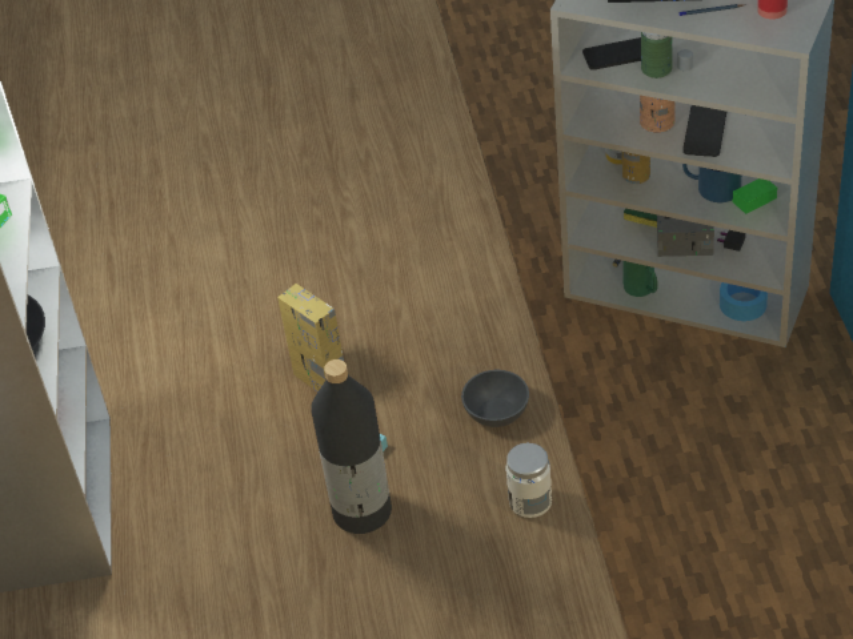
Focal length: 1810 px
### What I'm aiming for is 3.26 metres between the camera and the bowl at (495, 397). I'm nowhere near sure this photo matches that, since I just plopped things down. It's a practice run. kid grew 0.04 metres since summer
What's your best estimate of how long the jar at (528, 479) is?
0.11 metres

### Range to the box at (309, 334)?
2.72 metres

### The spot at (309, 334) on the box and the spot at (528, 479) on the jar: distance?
0.41 metres

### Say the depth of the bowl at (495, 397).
2.77 metres

